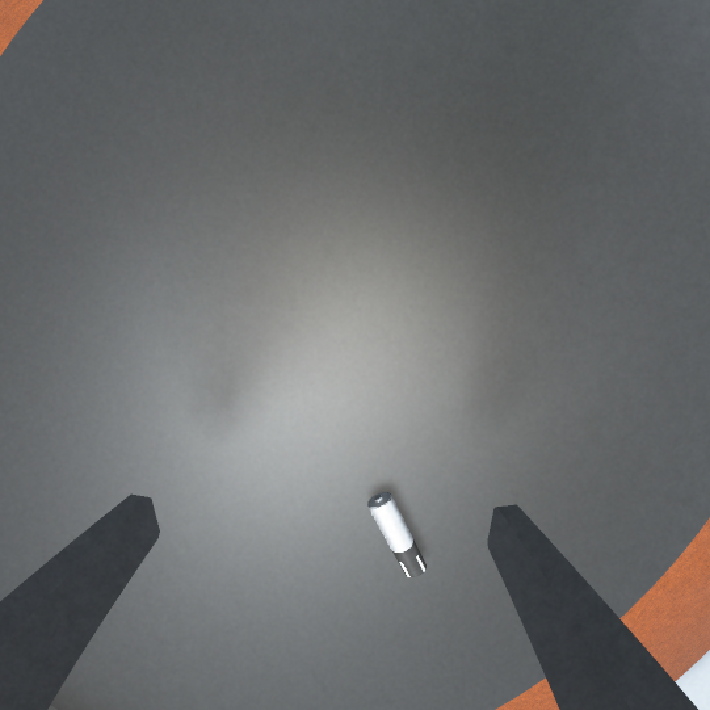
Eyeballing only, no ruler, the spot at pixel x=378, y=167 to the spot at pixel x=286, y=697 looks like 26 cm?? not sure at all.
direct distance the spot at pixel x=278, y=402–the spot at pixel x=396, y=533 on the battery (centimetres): 7
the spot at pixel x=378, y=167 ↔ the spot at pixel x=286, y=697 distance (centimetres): 31
